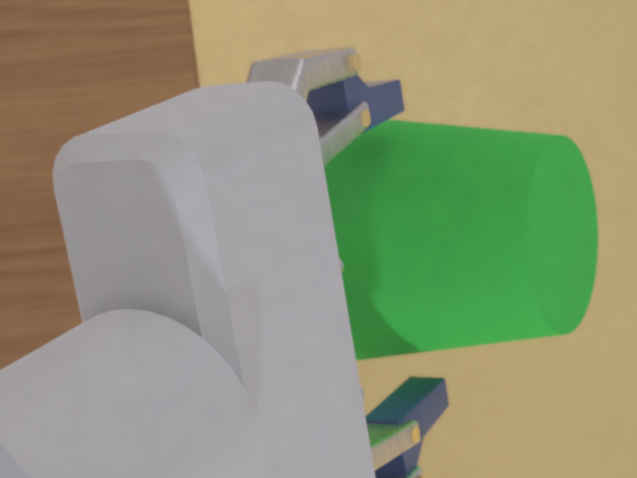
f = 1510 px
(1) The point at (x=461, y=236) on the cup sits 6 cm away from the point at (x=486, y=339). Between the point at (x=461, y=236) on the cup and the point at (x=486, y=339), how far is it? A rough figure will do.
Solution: 6 cm.
